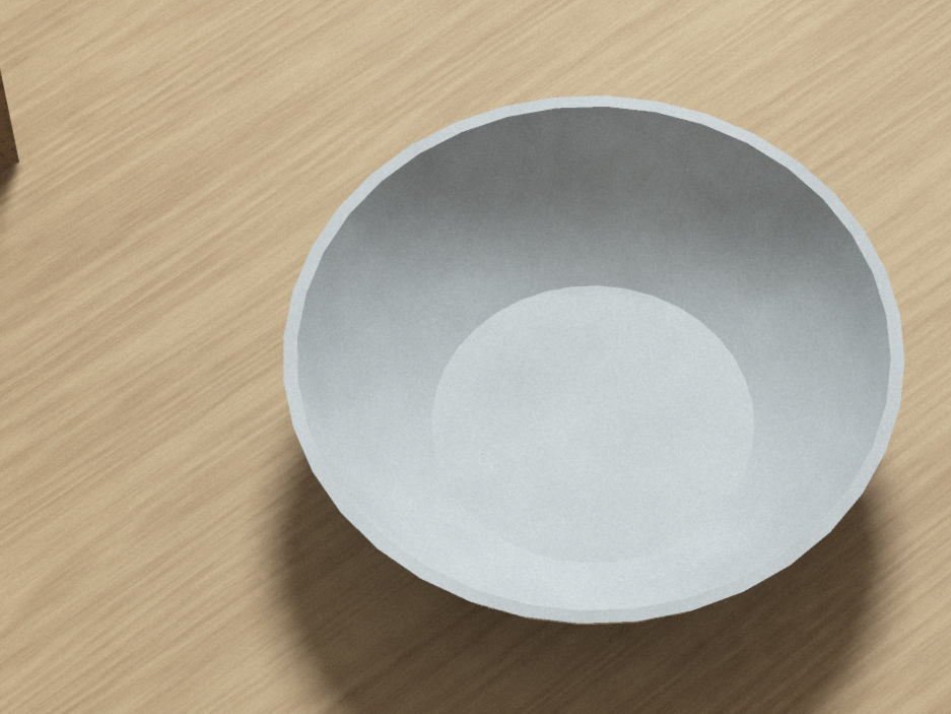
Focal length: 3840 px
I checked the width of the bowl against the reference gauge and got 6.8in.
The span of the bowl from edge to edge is 6.8in.
